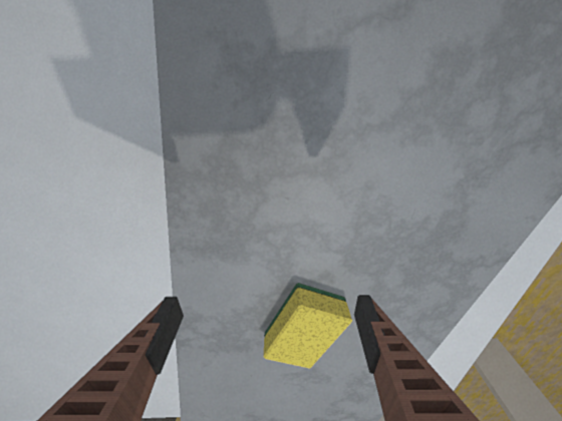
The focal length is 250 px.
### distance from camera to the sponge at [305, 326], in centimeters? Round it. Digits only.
24

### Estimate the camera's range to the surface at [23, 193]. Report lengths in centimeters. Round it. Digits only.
20

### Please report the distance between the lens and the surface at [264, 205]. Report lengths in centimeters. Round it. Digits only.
21

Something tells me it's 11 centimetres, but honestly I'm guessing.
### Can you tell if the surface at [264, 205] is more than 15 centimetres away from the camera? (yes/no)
Yes.

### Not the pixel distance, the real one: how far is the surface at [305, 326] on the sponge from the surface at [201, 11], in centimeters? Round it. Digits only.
26

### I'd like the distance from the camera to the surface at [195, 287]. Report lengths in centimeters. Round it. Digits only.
25

